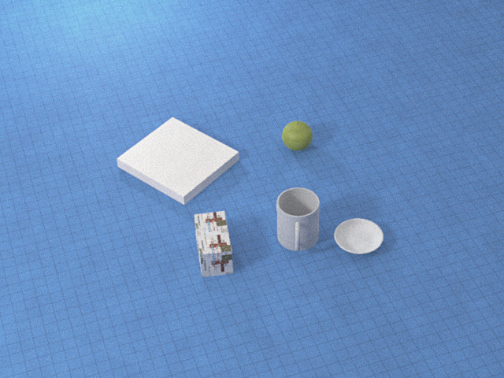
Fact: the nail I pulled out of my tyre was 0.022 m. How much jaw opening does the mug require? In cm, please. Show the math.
Depth ≈ 225.0 cm
Edge pixels: (277, 219), (318, 219)
Span in the image = 318 - 277 = 41 px
Focal length ≈ 1060 px
True span = depth × span in the image / focal length = 225.0 × 41 / 1060 = 8.7 cm
